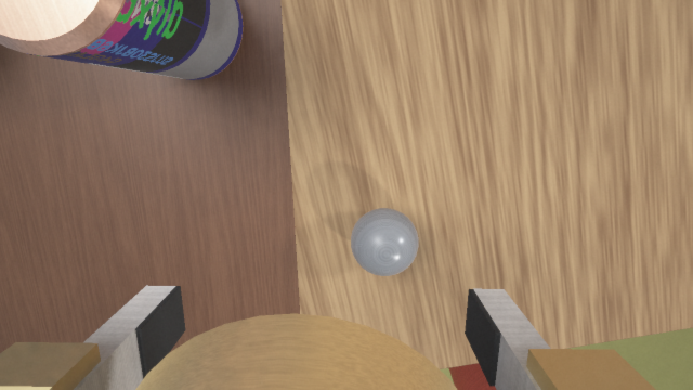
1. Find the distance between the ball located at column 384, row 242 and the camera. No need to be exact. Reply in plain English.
About 22 centimetres from the camera.
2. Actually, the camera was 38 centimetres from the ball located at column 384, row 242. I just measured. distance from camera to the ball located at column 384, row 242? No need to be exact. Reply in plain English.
Based on your figure, 38 centimetres.
